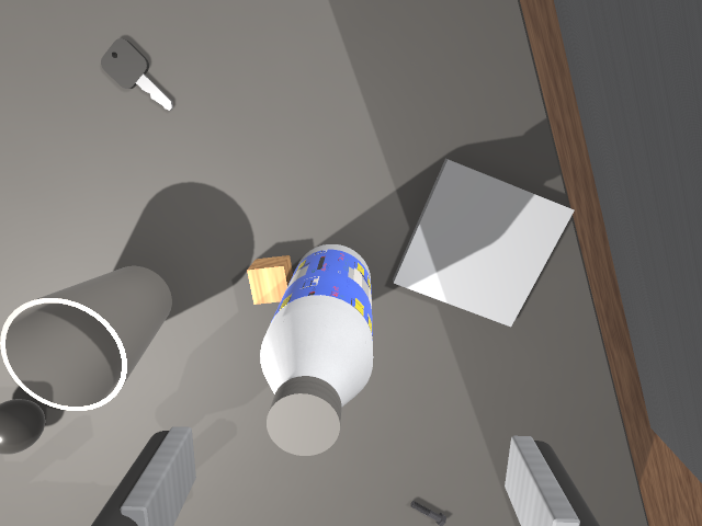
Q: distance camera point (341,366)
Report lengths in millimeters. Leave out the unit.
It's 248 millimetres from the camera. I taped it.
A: 248
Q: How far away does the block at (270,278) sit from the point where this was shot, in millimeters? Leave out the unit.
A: 384
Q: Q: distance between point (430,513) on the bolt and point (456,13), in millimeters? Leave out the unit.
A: 475
